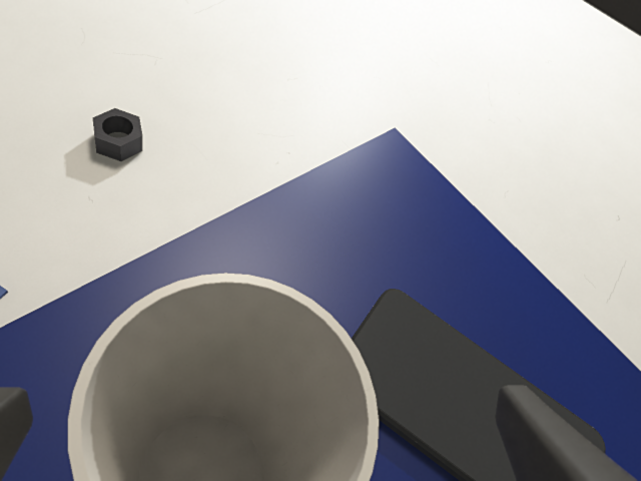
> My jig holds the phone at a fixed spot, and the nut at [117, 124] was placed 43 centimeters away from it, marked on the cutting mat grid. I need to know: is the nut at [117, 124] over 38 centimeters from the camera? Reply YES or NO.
YES
